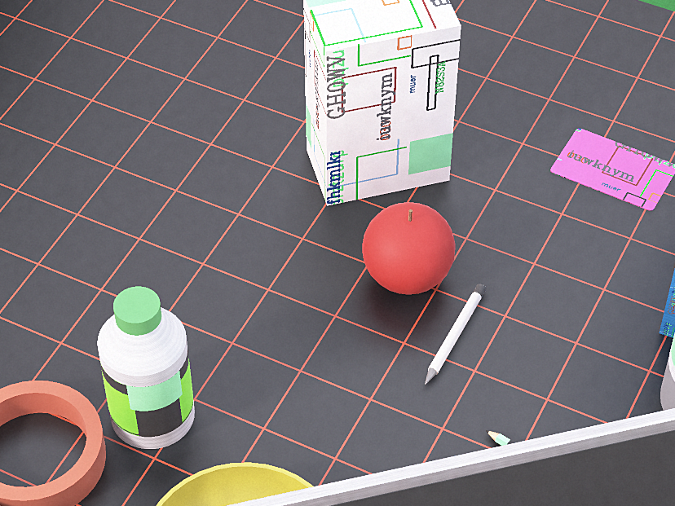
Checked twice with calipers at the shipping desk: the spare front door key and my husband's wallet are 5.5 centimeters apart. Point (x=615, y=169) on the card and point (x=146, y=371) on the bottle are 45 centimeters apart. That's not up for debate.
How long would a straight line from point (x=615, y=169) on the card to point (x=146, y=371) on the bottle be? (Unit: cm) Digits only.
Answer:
45
